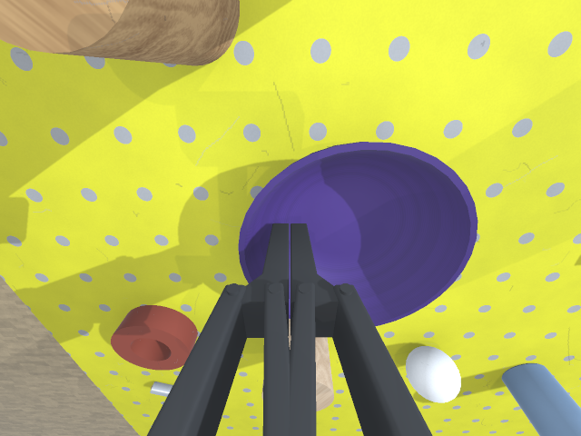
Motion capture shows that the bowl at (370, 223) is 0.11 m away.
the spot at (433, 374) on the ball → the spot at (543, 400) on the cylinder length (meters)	0.084
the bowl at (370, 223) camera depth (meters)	0.11
